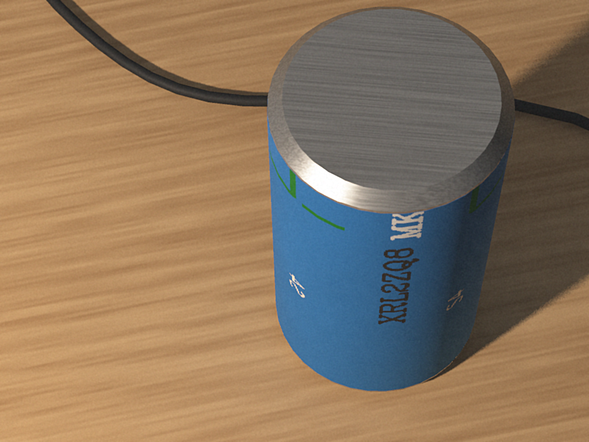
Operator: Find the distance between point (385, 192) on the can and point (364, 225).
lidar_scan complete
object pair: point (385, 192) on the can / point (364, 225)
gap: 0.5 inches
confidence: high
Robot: 0.5 inches
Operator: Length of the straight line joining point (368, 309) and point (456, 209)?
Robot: 2 inches
